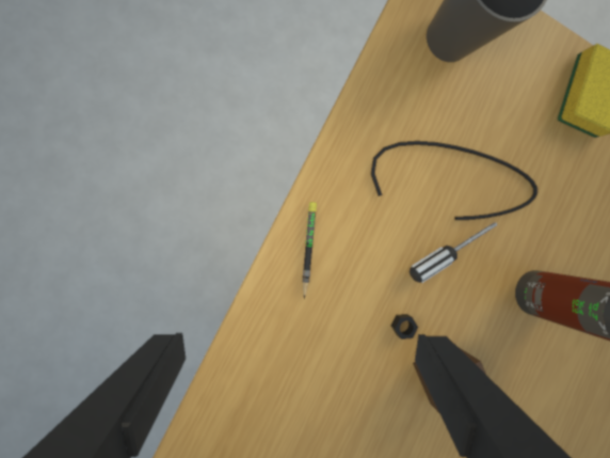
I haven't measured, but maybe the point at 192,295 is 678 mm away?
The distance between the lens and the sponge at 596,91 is 383 mm.
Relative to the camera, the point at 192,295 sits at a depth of 1051 mm.
